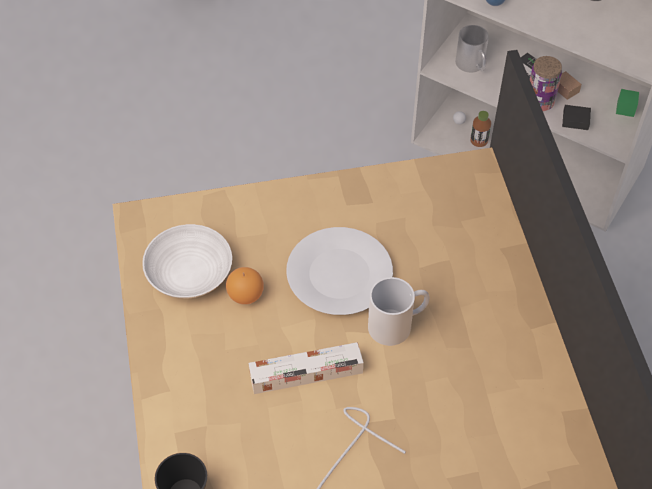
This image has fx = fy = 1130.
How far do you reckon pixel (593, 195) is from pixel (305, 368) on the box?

1.55 metres

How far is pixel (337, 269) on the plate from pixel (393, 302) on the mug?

0.14 metres

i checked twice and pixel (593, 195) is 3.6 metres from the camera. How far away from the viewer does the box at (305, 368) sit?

2.21 metres

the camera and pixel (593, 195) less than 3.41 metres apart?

No

